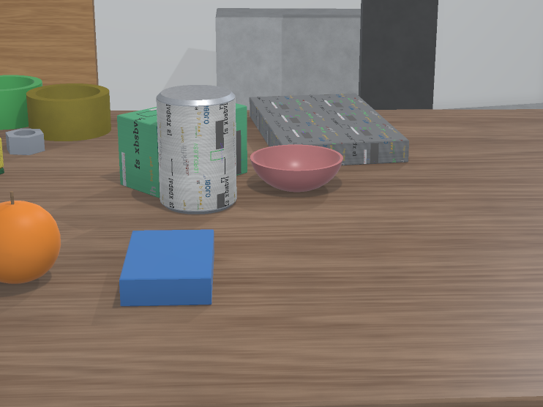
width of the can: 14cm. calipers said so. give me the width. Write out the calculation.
Real size: about 14.0 cm (your figure)
No estimate is needed, so the answer is 14.0 cm.
